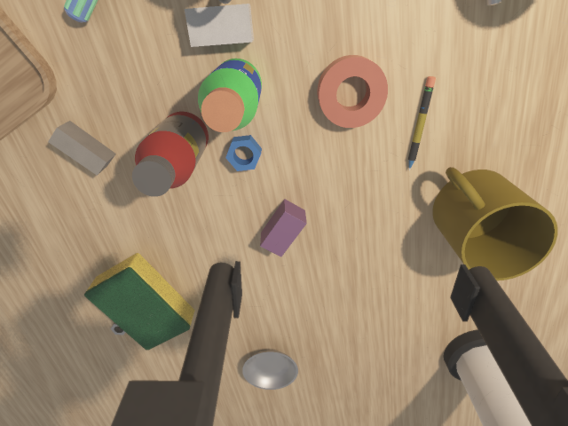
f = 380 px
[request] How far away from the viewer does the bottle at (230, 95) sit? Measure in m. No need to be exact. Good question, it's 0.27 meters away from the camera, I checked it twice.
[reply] 0.27 meters
